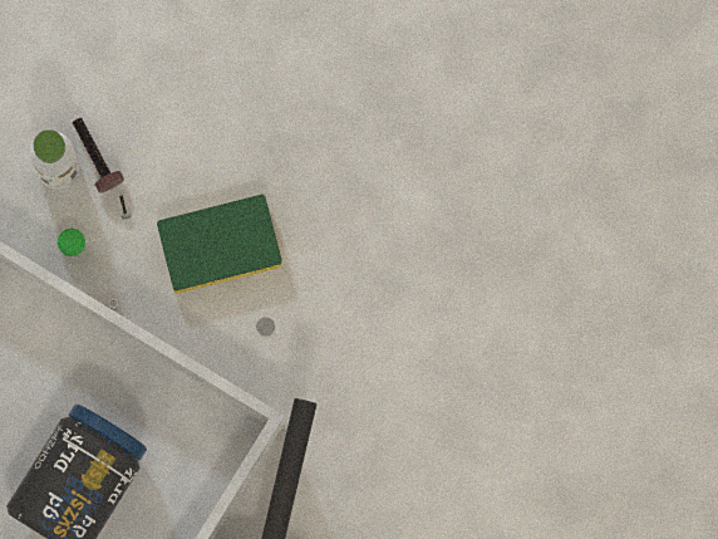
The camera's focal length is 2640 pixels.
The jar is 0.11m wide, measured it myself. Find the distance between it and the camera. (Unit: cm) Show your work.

Real span: about 11.0 cm (given)
Edges: (38, 455), (117, 505)
Span in pixels = sqrt((117 - 38)^2 + (505 - 455)^2) = 93 px
Distance = focal length * real span / span in pixels = 2640 * 11.0 / 93 = 312.3 cm
